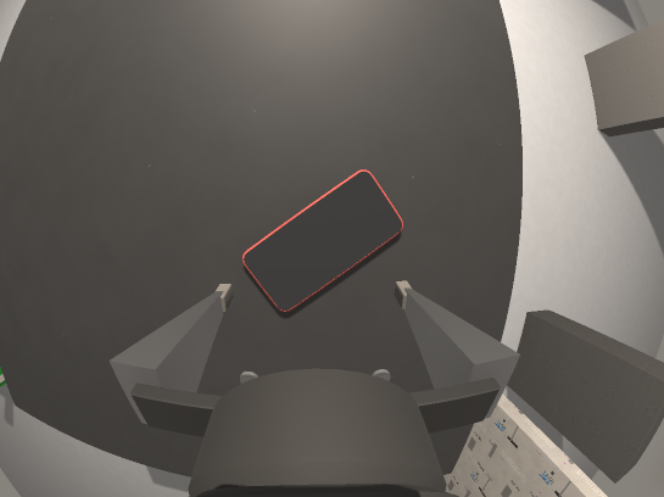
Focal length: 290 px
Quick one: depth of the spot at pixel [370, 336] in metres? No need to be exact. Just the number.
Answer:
0.31
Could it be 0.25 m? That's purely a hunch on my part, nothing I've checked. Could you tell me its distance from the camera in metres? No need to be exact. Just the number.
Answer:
0.31
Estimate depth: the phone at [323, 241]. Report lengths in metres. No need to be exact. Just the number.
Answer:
0.29
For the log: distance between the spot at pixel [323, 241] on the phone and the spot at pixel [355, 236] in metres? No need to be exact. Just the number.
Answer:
0.03
